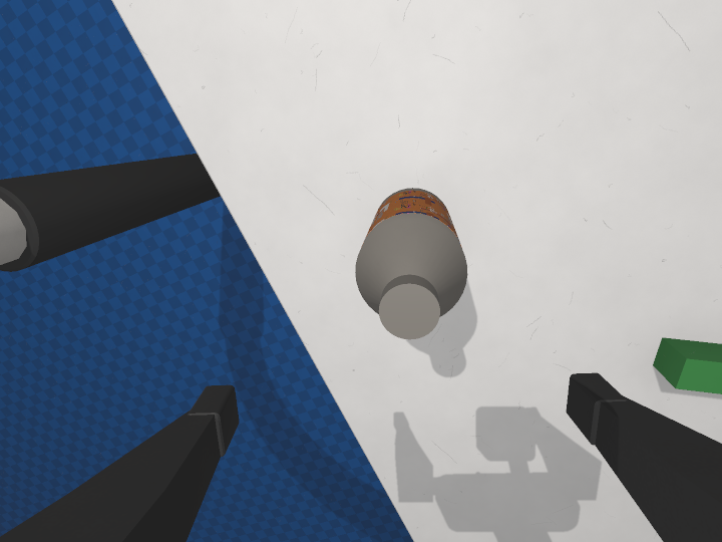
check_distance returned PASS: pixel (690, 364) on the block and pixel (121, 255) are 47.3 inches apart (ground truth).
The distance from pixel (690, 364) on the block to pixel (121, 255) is 47.3 inches.
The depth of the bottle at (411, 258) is 9 inches.
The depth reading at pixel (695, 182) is 13.5 inches.
